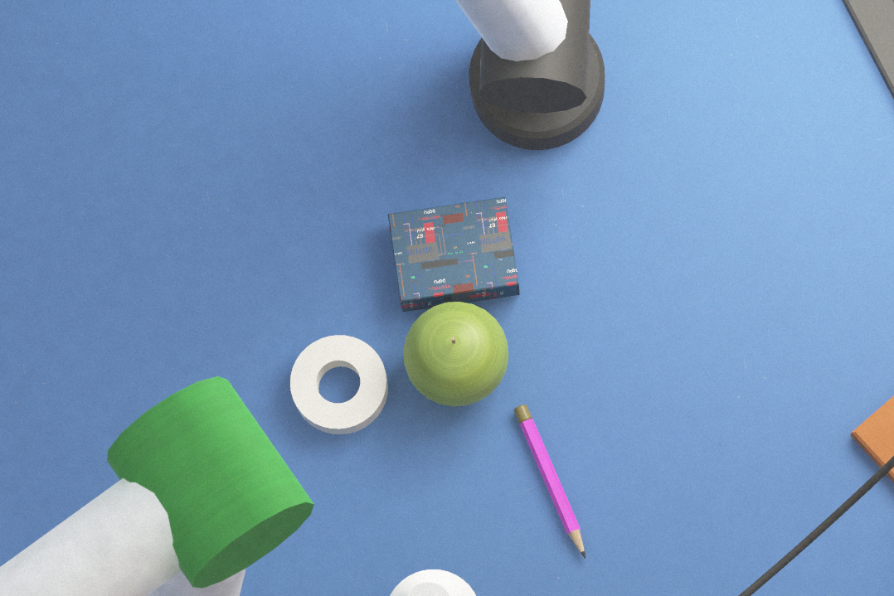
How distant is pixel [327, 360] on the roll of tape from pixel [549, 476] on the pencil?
Roughly 0.18 metres in a straight line.

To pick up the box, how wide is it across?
I'd put it at 0.09 metres.

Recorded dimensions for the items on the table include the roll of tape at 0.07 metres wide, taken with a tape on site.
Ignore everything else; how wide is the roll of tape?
Based on your figure, 0.07 metres.

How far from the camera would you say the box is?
The depth is 2.05 metres.

